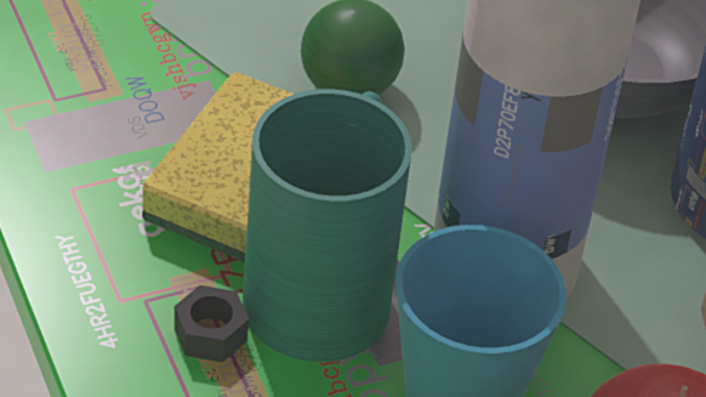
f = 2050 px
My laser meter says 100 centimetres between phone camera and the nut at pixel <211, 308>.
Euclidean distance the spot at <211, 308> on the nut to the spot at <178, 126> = 13.7 centimetres
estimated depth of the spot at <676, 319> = 102.6 centimetres
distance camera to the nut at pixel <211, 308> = 100 centimetres
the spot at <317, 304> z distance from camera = 96.2 centimetres
